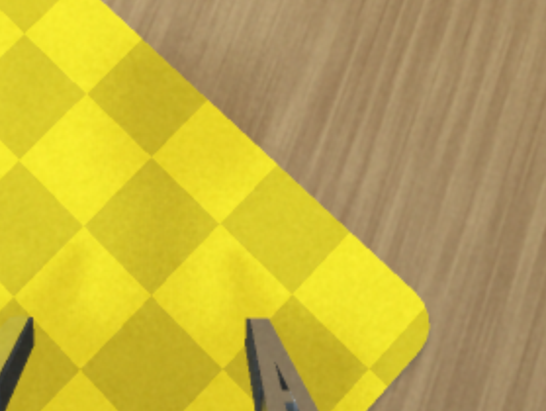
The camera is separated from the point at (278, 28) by 225 millimetres.
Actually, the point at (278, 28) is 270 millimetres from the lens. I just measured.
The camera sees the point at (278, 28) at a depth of 270 millimetres.
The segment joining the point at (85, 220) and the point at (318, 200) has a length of 99 millimetres.
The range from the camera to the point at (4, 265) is 253 millimetres.
